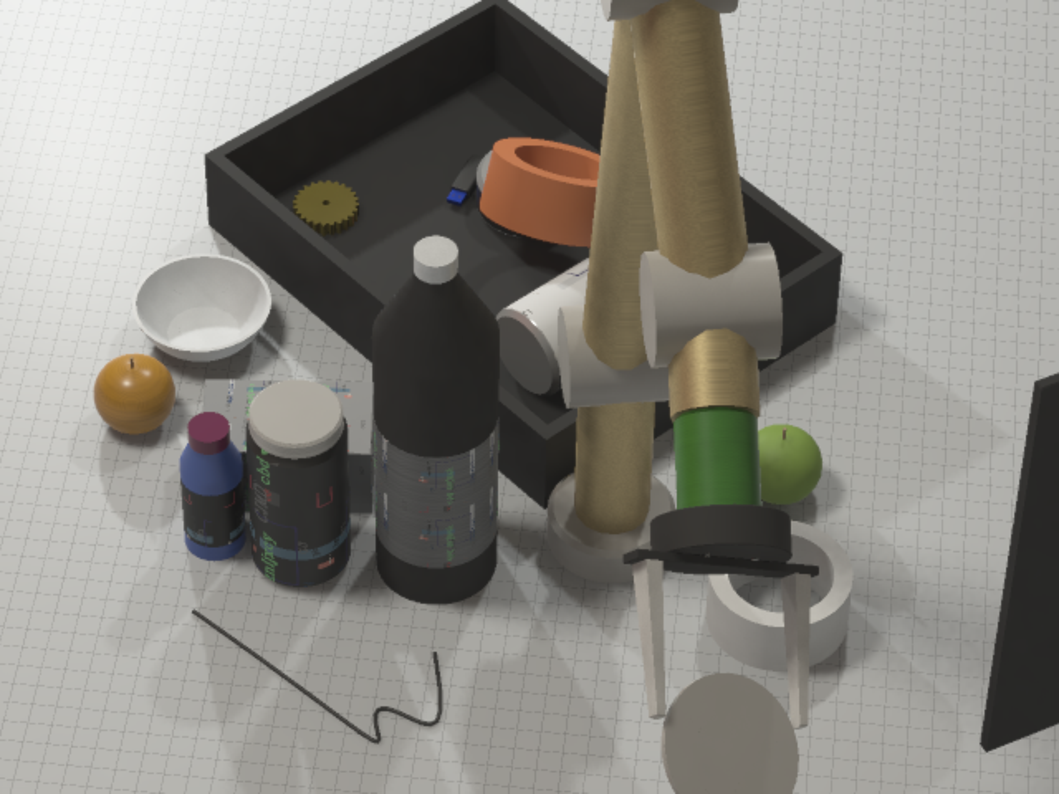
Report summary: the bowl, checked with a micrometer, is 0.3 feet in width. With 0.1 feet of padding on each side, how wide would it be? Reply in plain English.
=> That comes to 0.5 feet.
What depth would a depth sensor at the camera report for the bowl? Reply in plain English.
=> The depth is 9 feet.
